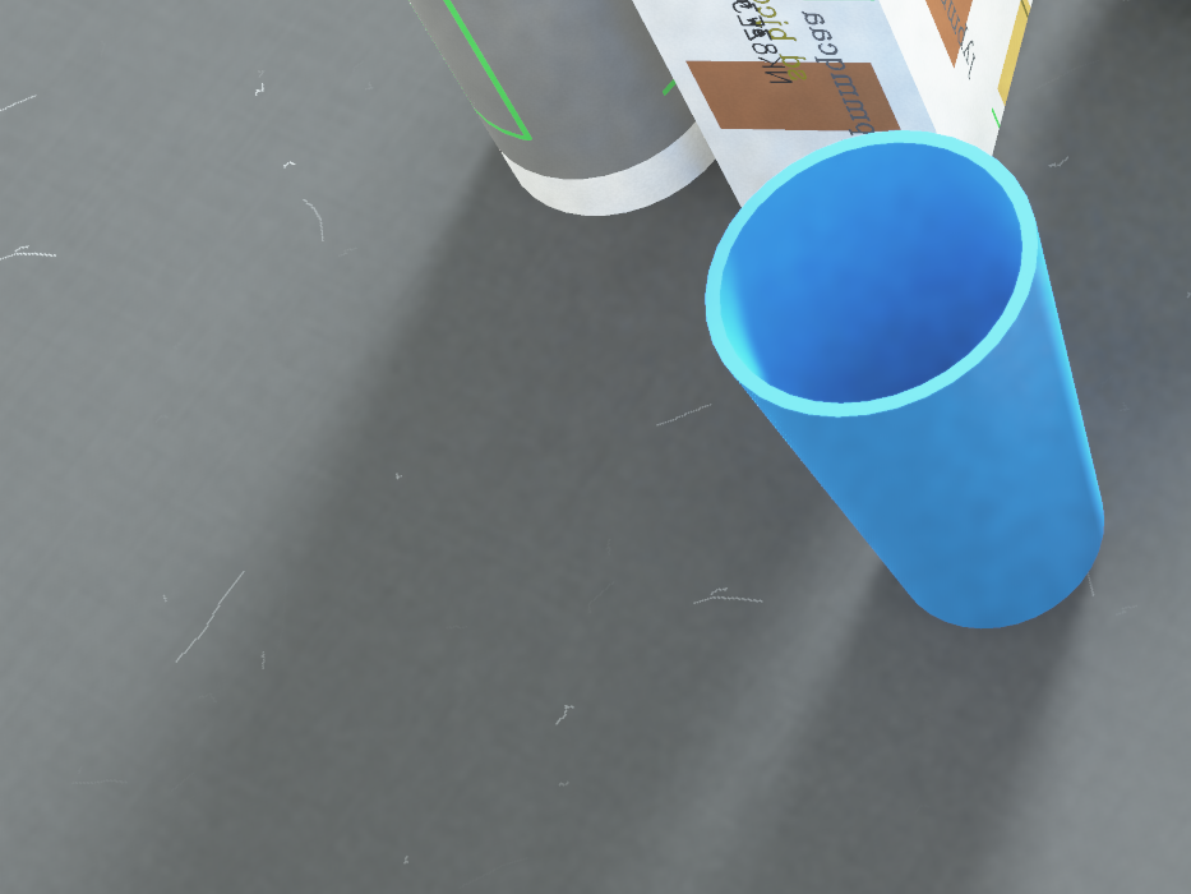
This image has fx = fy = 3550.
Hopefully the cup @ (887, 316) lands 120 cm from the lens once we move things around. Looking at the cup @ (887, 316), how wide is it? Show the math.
Distance ≈ 69.3 cm
Opposite edges: (769, 419), (1065, 349)
Size in pixels = sqrt((1065 - 769)^2 + (419 - 349)^2) = 304 px
Real size = distance * size in pixels / focal length = 69.3 * 304 / 3550 = 5.9 cm
